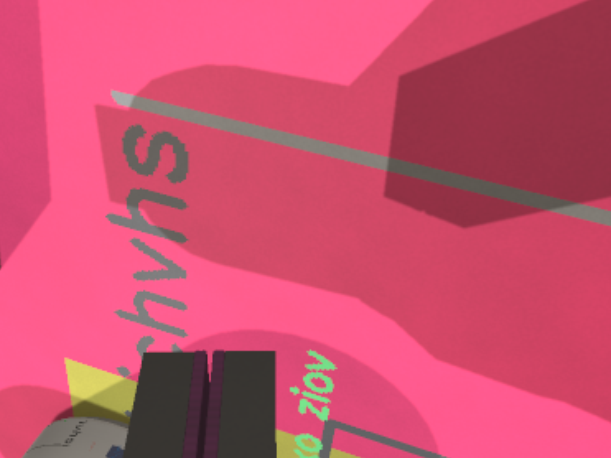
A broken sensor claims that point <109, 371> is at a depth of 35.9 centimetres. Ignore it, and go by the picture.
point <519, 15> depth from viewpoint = 11.2 centimetres
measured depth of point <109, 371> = 20.3 centimetres
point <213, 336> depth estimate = 18 centimetres
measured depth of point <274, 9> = 12.4 centimetres
